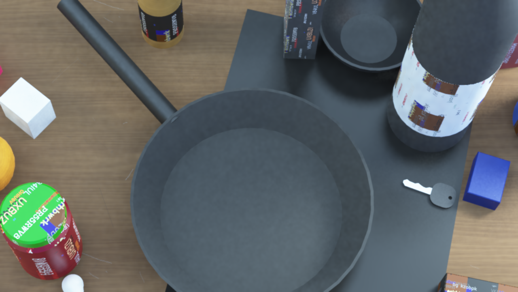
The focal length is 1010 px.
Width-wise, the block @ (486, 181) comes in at 3.7cm.
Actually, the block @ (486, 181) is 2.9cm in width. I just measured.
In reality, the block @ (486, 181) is 2.9cm wide.
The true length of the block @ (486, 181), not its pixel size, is 4.1cm.
